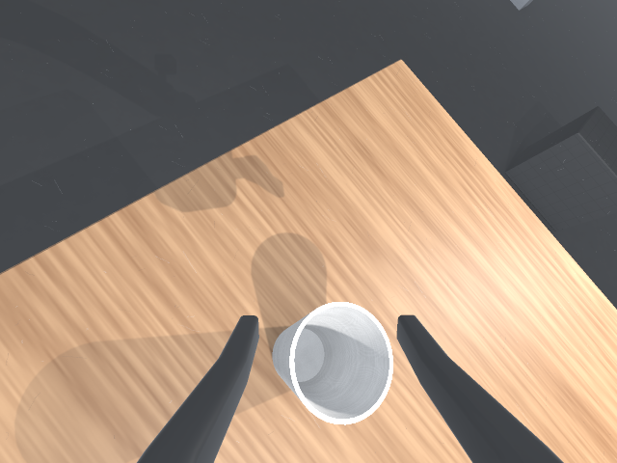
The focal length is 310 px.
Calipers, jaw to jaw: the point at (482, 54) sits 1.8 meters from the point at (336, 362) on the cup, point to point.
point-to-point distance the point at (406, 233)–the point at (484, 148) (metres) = 1.22
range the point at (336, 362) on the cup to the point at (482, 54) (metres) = 1.8
